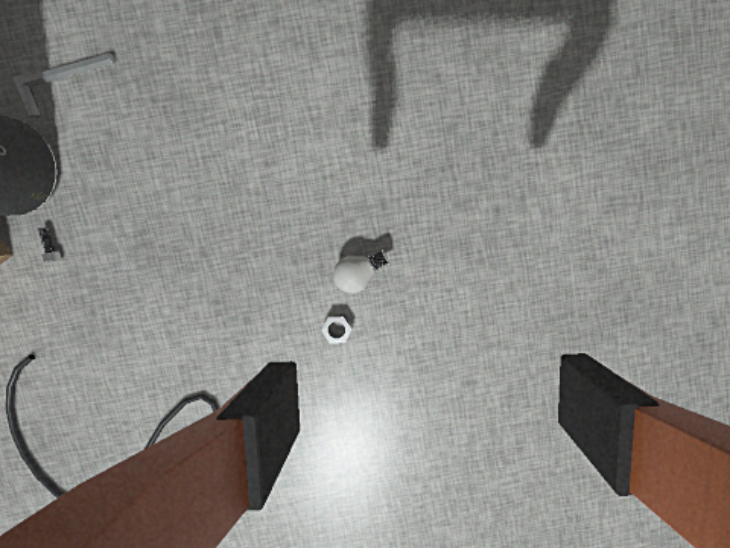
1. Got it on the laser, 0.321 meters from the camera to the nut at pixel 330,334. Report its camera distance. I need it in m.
Based on your figure, 0.321 meters.
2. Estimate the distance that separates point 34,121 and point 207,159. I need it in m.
I get 0.139 meters.
